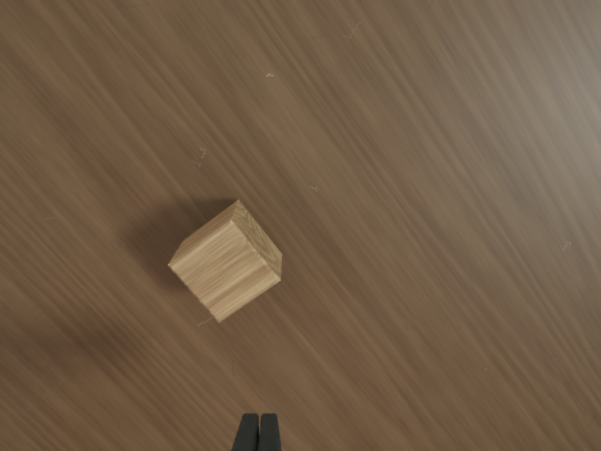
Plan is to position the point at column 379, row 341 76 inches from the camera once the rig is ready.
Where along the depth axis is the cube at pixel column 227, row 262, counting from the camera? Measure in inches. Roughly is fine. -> 6
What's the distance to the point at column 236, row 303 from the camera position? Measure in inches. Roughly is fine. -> 7
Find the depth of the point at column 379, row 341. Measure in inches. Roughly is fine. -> 8
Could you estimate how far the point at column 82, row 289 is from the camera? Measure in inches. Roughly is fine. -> 8
